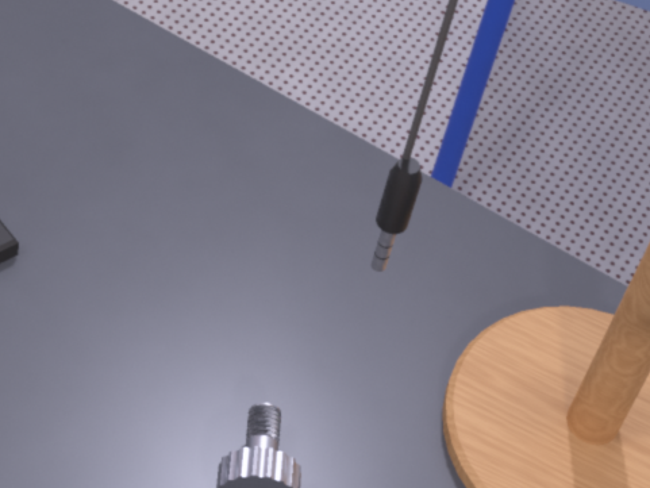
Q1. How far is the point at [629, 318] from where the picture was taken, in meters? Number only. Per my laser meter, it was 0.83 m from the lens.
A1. 0.83

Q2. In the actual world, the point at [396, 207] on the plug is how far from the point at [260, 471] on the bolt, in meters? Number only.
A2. 0.174

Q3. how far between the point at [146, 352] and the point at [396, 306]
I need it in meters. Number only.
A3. 0.139

